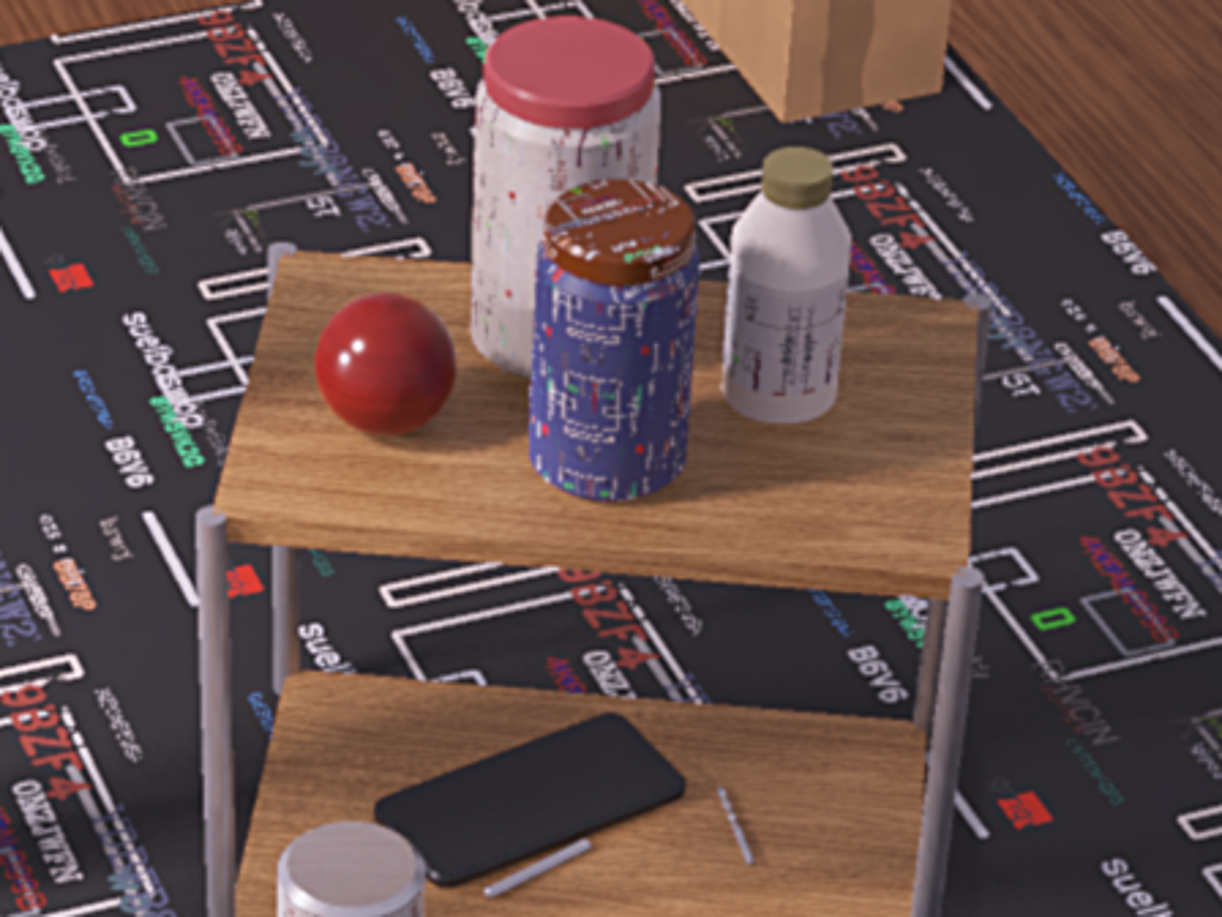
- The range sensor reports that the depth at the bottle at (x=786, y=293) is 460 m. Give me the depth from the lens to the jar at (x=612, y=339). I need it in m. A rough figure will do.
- Around 1.7 m.
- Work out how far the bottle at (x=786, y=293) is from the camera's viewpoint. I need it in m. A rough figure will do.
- About 1.8 m, going by the photo. Is 460 m a typo?
